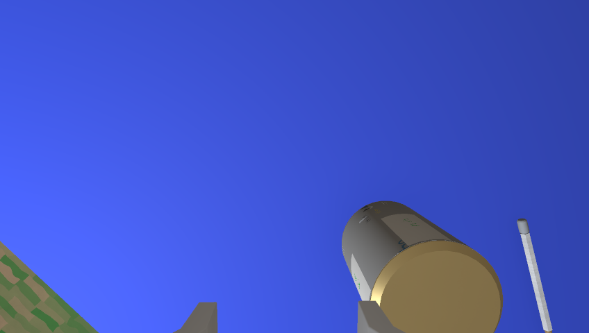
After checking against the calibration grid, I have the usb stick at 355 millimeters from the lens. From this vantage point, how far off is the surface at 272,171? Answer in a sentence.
The camera is 278 millimeters from the surface at 272,171.
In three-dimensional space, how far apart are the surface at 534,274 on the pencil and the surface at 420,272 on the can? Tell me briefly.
Approximately 183 millimeters.
